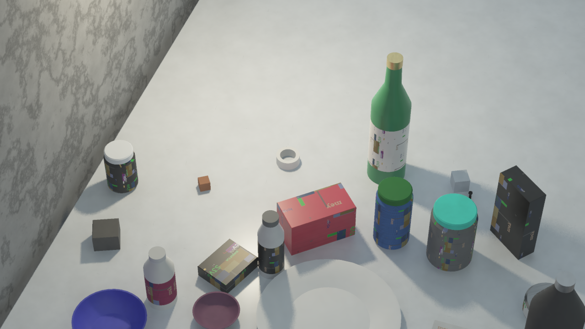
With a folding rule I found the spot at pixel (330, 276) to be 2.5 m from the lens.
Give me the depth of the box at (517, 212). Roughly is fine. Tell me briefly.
2.5 m.
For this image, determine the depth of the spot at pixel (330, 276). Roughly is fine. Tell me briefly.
2.5 m from the camera.
